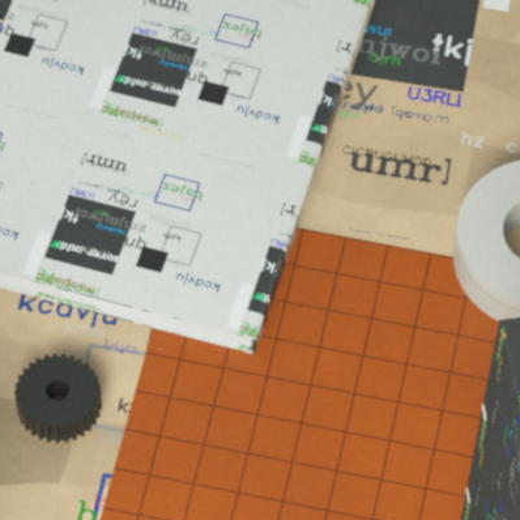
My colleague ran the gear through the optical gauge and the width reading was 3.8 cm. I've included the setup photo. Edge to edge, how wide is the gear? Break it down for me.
True size = 3.8 cm (as stated)
So the width is 3.8 cm.
